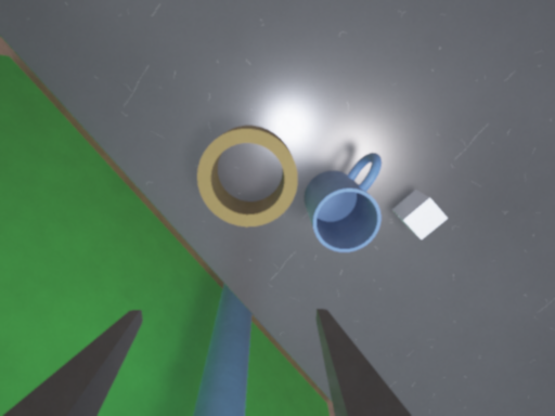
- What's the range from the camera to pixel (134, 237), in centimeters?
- 86.4 centimeters
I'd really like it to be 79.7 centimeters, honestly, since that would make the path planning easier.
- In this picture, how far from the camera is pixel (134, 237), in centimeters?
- 86.4 centimeters
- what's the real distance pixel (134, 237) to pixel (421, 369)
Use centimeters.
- 72.9 centimeters
